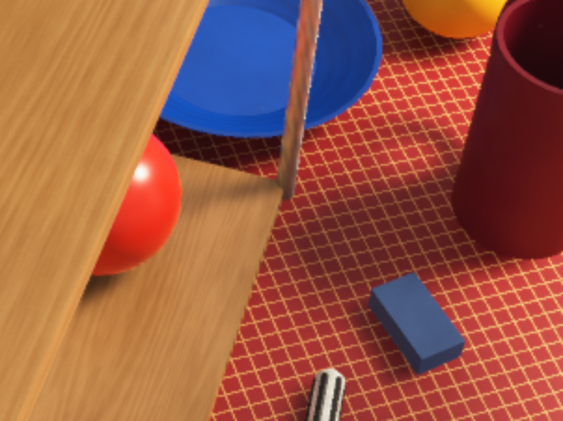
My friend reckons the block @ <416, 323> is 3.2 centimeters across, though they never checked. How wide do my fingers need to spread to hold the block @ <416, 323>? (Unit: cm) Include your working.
Distance from the camera ≈ 65.7 cm
Endpoints: (393, 338), (439, 306)
Span in the image = sqrt((439 - 393)^2 + (338 - 306)^2) = 56 px
Focal length ≈ 1420 px
Physical span = distance from the camera * span in the image / focal length = 65.7 * 56 / 1420 = 2.6 cm
